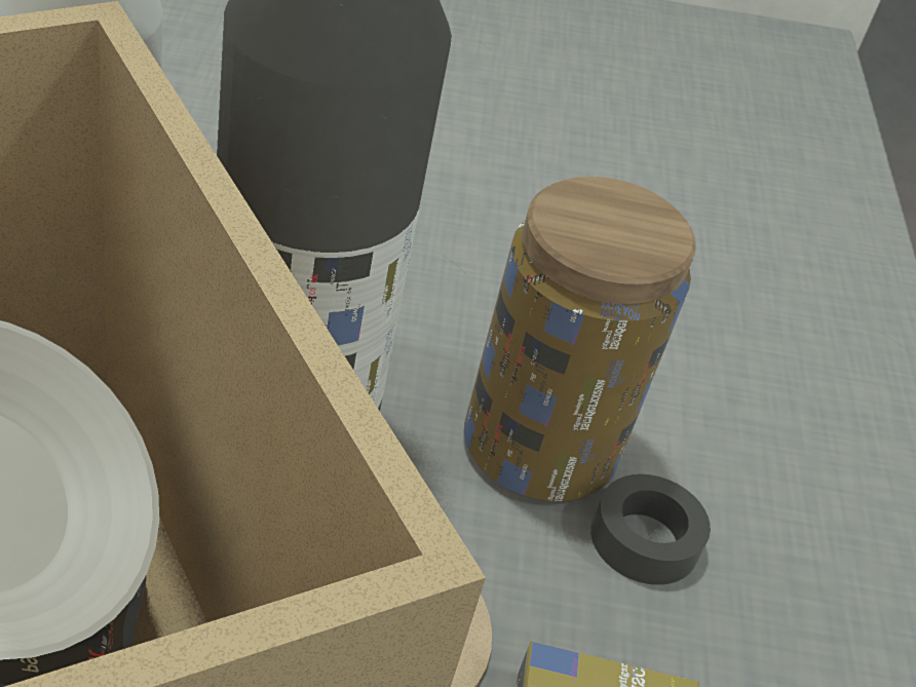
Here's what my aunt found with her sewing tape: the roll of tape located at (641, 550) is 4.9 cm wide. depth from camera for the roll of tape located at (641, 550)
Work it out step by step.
Actual size ≈ 4.9 cm (given)
Endpoints: (598, 503), (699, 554)
Size in pixels = √((699 − 598)² + (554 − 503)²) = 113 px
Focal length ≈ 1280 px
Distance from the camera = focal length × actual size / size in pixels = 1280 × 4.9 / 113 = 55.5 cm
